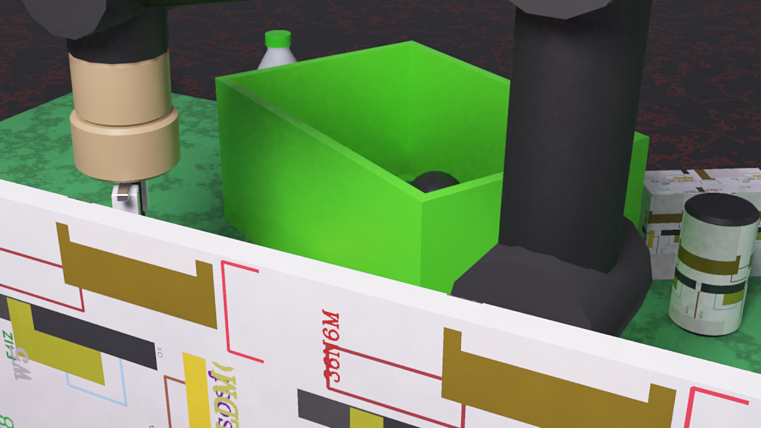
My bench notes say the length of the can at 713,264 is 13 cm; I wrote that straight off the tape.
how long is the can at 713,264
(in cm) 13 cm
